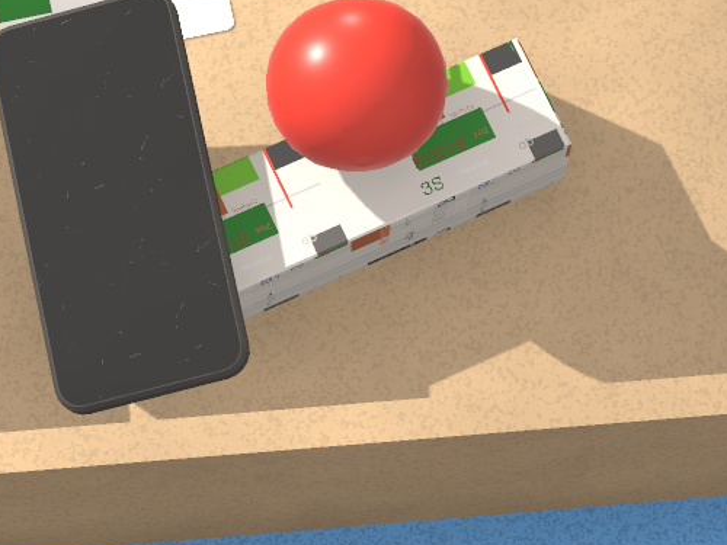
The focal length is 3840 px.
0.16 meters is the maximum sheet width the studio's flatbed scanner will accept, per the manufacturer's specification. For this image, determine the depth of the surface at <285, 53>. 1.34 meters.
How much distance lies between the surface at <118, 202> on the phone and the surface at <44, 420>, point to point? 0.09 meters.
